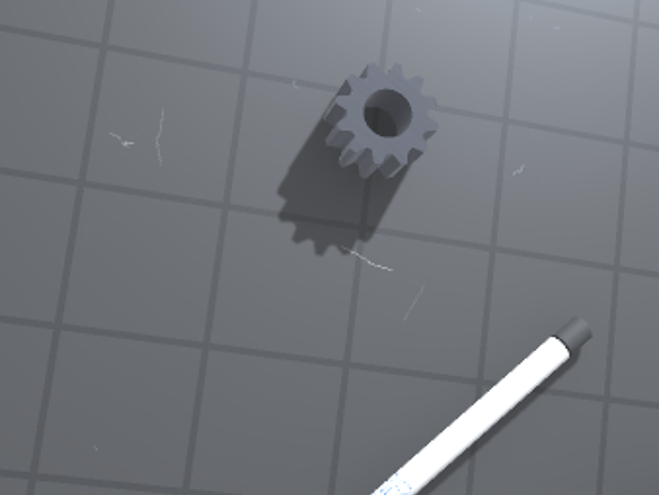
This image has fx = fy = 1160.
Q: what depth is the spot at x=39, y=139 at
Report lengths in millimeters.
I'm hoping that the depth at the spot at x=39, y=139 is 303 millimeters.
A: approx. 348 mm
